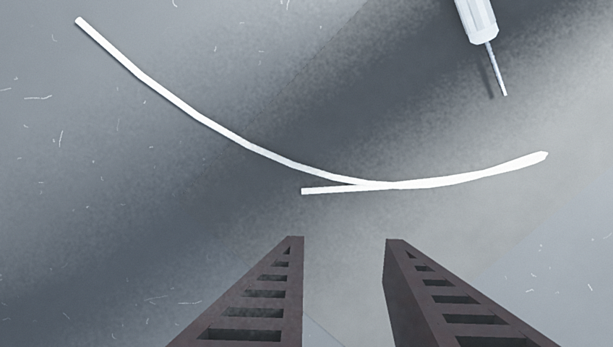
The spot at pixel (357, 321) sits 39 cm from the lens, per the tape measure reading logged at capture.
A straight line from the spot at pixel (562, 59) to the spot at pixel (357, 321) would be 25 cm long.
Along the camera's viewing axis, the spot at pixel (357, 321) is 39 cm out.
